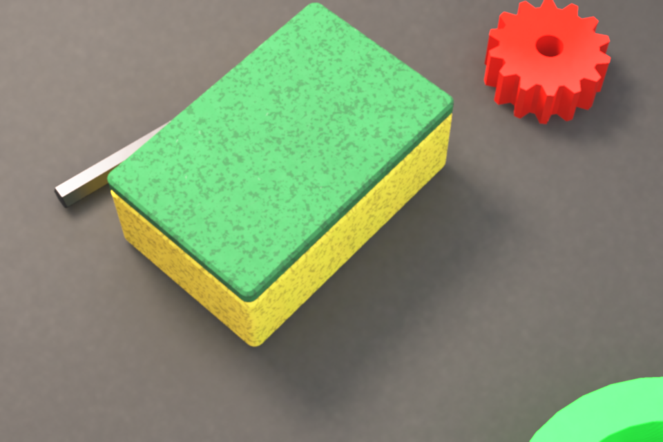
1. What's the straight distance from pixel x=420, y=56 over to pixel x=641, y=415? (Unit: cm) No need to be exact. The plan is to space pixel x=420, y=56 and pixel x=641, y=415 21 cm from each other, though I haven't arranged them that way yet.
16 cm
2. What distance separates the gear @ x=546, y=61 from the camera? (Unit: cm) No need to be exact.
41 cm
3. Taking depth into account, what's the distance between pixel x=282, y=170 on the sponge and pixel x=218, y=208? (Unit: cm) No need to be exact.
2 cm
